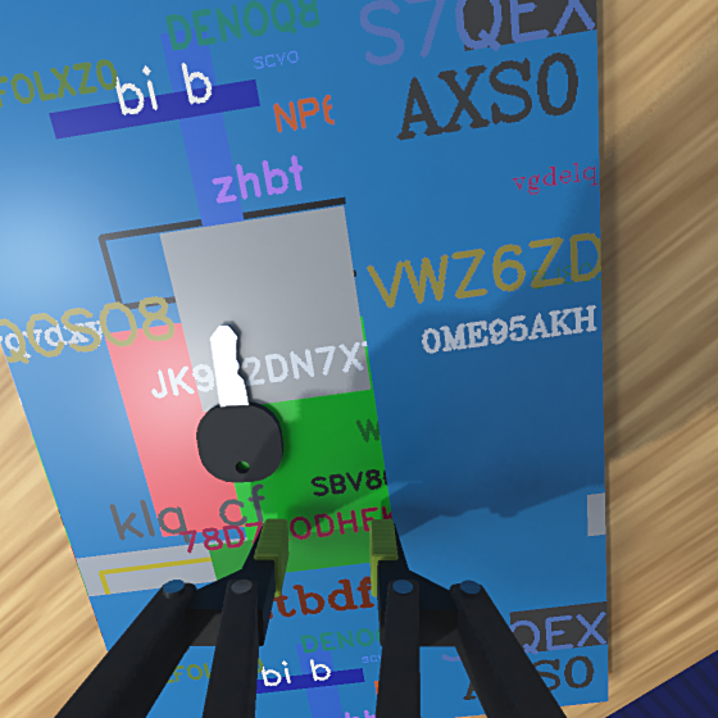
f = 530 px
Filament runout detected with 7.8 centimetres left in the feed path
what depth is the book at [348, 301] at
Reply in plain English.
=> Somewhere near 13.7 centimetres.
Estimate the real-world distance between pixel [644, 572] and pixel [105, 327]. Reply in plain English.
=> Roughly 18.1 centimetres.
